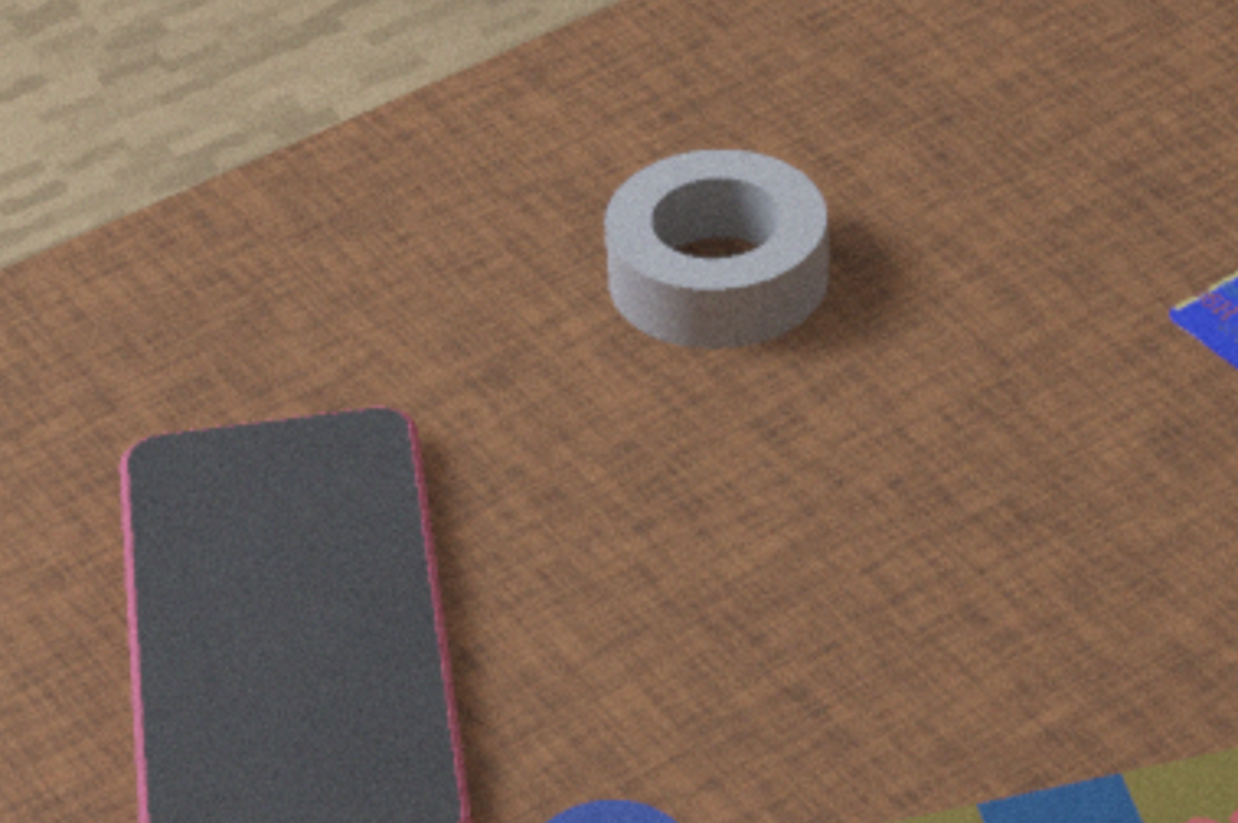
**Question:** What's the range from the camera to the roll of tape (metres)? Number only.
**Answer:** 1.061

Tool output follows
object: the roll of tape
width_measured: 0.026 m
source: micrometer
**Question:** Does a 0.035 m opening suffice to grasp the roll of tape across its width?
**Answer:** Yes.

